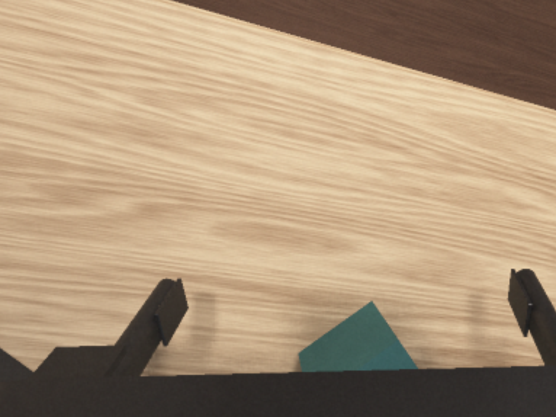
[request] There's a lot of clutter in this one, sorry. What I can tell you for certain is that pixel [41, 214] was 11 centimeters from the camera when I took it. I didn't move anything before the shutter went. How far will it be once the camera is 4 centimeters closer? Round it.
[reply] 7 centimeters
